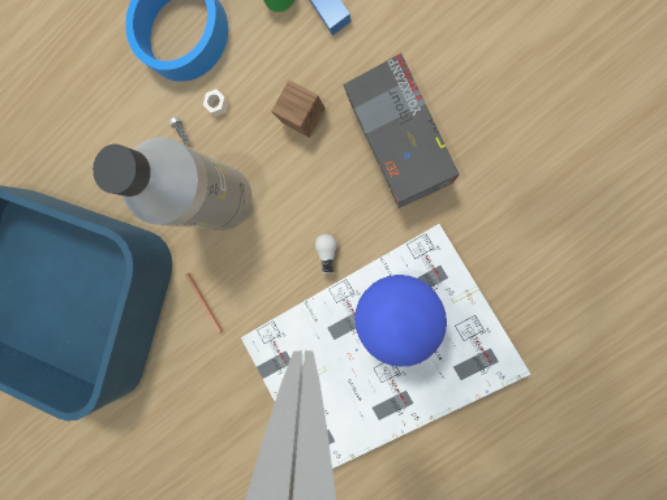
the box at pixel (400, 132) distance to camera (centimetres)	28.2
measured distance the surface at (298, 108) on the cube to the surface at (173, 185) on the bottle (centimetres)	12.3
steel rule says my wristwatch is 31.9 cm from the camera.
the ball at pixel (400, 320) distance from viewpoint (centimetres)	23.9
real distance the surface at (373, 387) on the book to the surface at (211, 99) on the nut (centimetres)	30.1
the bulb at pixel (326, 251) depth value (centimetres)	31.3
